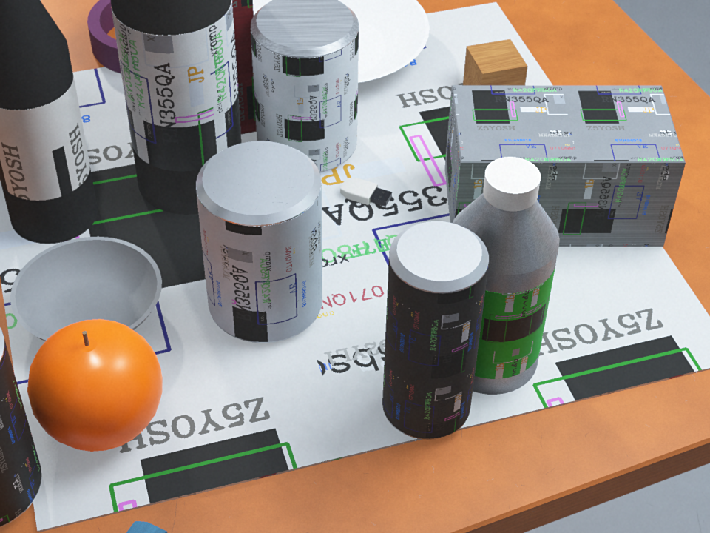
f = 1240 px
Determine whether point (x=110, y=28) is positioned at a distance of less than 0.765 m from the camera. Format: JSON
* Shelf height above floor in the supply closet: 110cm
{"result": false}
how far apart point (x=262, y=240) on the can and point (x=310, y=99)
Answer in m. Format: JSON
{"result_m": 0.165}
